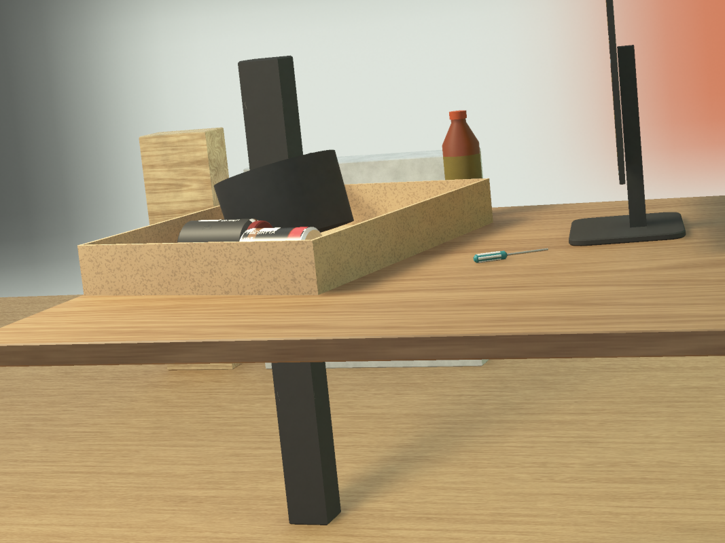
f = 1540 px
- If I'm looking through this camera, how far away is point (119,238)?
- Around 2.34 metres.
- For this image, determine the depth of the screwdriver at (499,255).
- Around 2.2 metres.
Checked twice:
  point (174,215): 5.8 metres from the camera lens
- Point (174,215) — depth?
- 5.8 metres.
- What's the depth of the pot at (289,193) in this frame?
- Around 2.34 metres.
